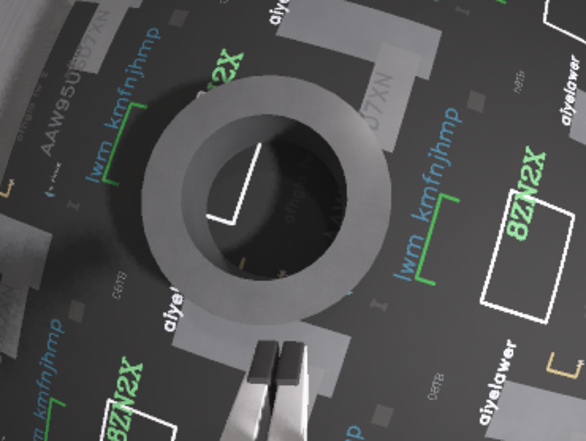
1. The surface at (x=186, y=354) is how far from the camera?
around 24.5 cm
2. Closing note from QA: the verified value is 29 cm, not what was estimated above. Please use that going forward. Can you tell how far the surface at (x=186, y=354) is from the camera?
29 cm
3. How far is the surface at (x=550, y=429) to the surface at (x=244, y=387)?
around 27.5 cm
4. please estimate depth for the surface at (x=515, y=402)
around 27.2 cm
